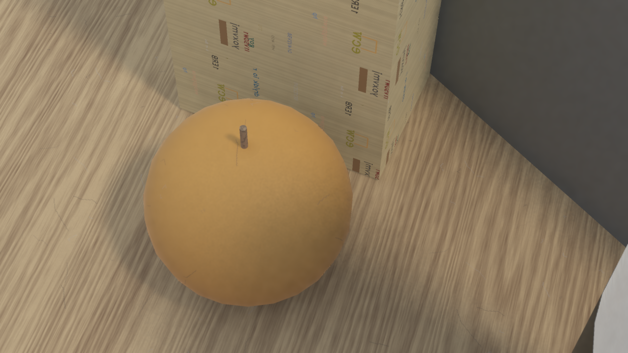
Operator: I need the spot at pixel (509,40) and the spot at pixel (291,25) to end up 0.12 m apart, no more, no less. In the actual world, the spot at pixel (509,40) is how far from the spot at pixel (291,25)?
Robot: 0.088 m
